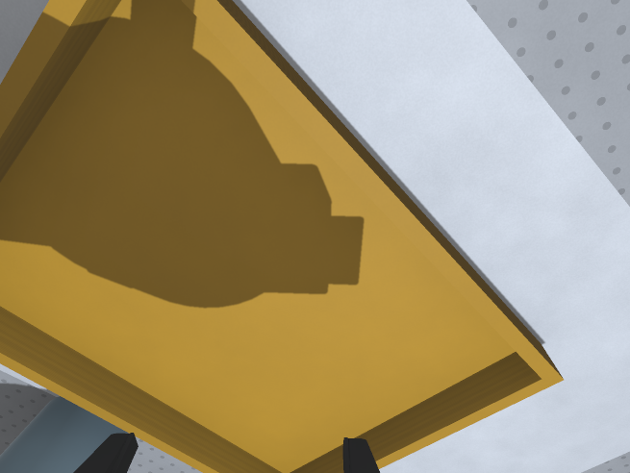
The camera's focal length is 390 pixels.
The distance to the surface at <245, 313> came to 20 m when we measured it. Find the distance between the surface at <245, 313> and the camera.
I think there's been a mix-up: it looks like 20 cm, not 20 m.

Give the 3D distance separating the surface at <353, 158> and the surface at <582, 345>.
approx 17.2 cm

